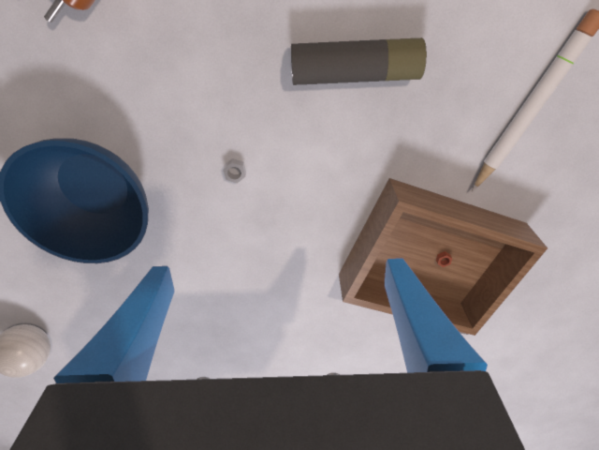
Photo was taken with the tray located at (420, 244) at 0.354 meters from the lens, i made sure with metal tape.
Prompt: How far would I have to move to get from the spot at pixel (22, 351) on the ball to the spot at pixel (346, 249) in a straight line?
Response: 0.29 meters

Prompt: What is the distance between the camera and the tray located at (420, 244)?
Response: 0.354 meters

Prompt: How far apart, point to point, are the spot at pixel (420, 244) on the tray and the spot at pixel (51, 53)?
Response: 0.295 meters

